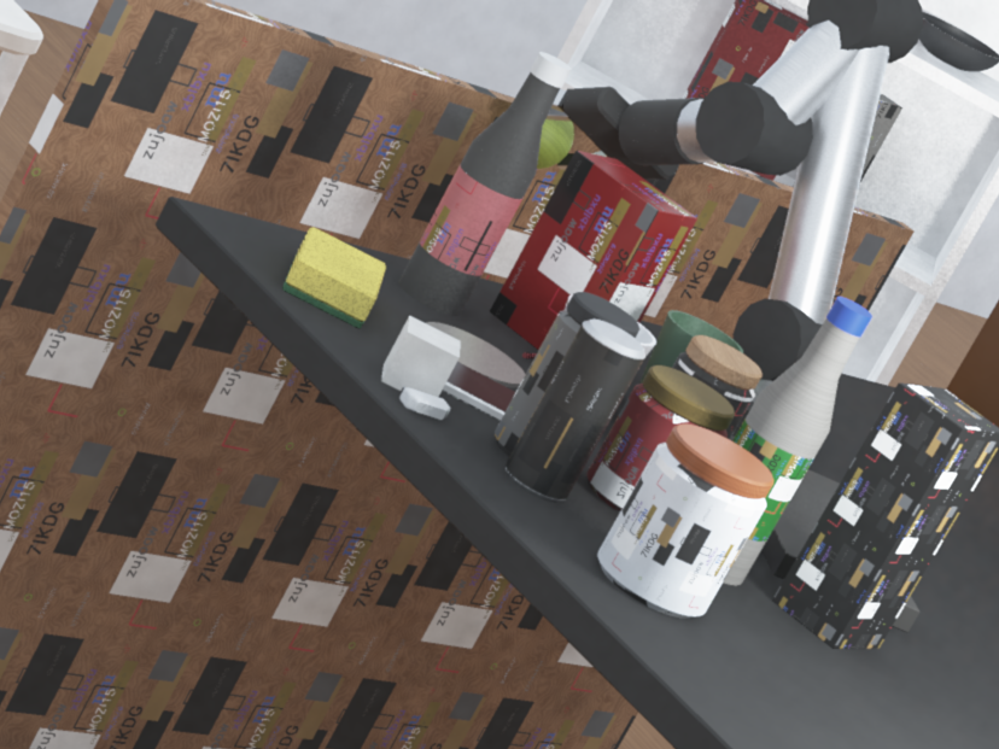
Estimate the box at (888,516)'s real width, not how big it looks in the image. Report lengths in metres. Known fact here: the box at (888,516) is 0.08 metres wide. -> 0.08 metres
